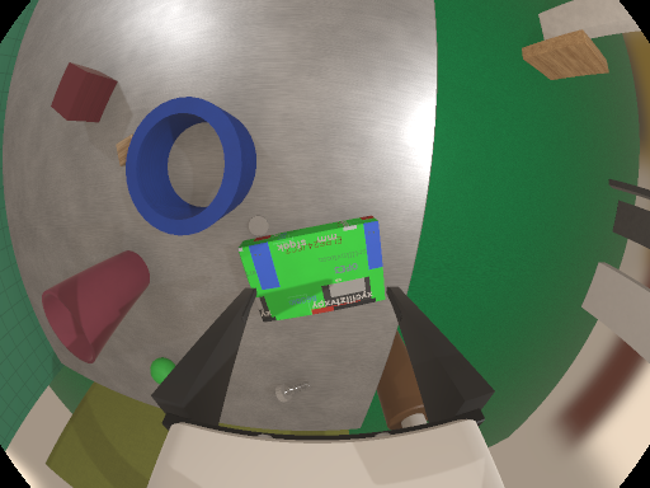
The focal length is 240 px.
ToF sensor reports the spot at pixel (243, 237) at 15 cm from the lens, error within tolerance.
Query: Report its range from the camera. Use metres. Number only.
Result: 0.15
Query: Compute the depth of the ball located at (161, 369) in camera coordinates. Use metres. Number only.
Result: 0.162
